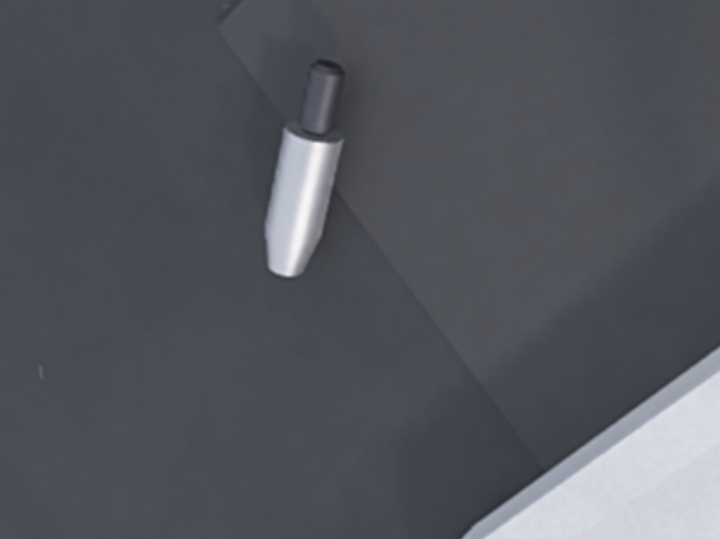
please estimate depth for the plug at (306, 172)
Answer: Looks like 15.7 centimetres.
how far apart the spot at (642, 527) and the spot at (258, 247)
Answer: Roughly 7.8 centimetres.
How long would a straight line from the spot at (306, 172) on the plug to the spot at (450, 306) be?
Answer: They're about 3.1 centimetres apart.
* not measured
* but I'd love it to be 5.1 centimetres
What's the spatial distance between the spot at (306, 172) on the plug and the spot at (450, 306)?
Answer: Approximately 3.1 centimetres.
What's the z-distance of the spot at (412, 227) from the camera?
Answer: 16.1 centimetres from the camera.
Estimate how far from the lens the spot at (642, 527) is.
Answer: 15.6 centimetres or so.
